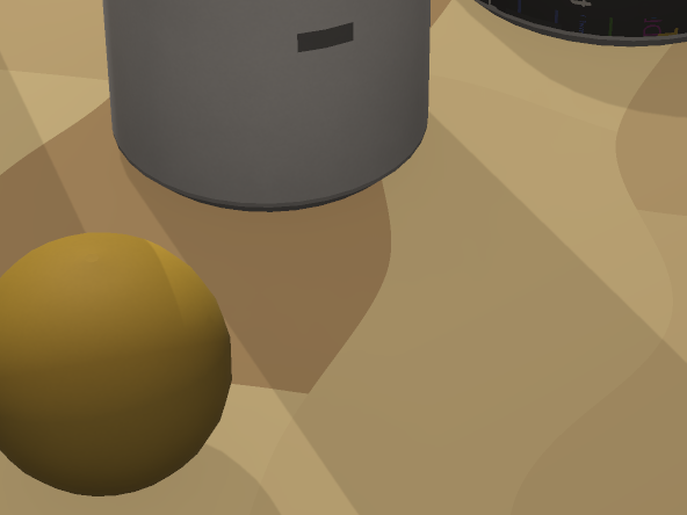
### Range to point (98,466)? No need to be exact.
15 inches.

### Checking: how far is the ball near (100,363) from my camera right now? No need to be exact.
15 inches.

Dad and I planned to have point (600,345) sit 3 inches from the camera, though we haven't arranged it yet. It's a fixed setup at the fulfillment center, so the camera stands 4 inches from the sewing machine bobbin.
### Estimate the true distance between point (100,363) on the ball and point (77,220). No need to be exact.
4 inches.

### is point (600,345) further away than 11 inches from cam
Yep.

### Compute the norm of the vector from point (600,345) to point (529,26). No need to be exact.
4 inches.

